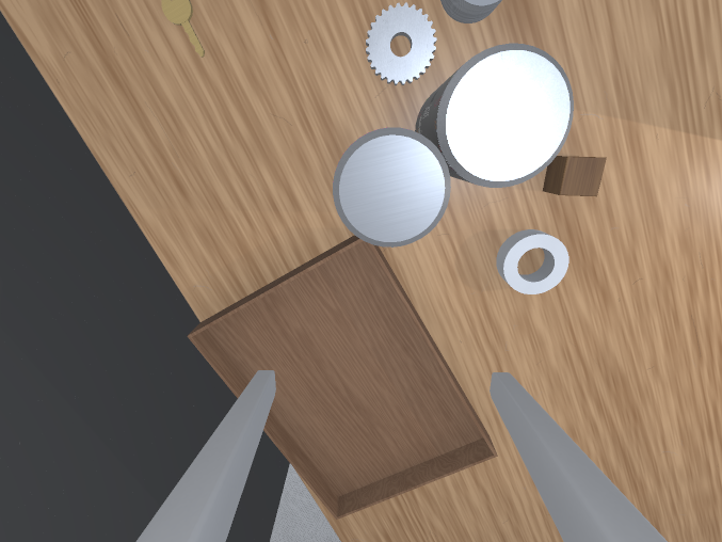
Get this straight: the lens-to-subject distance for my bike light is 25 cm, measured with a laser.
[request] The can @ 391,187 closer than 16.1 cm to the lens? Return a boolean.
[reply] False
